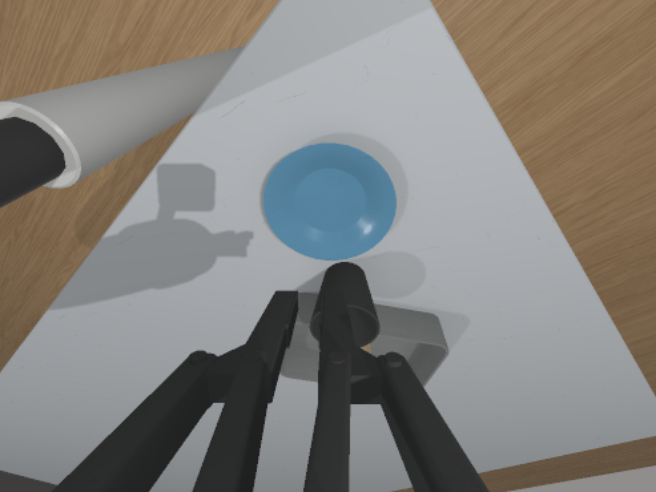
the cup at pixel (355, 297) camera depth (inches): 13.5
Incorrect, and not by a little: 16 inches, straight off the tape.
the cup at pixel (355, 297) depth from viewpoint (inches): 16
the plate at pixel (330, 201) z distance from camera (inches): 16.3
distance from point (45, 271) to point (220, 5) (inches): 80.1
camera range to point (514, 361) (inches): 24.4
